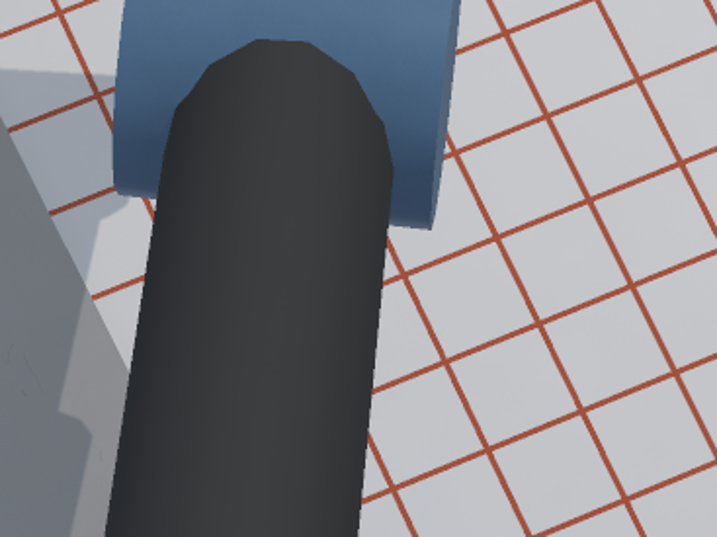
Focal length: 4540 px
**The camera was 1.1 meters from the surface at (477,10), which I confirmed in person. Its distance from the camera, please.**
1.1 meters.

